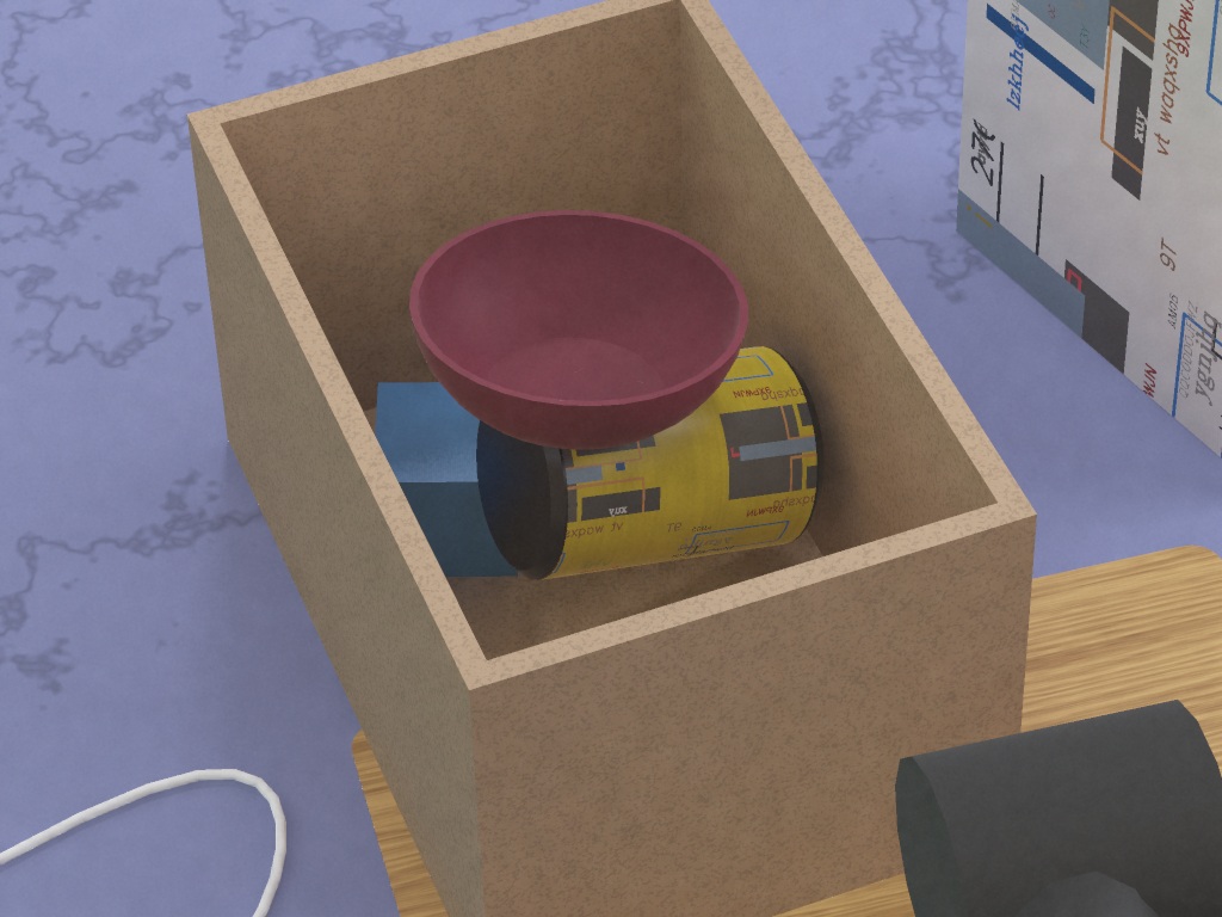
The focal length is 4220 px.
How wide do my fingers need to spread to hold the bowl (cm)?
12
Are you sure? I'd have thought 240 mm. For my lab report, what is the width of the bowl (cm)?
12
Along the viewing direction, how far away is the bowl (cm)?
153
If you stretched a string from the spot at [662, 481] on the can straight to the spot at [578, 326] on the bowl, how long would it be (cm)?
7
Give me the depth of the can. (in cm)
151
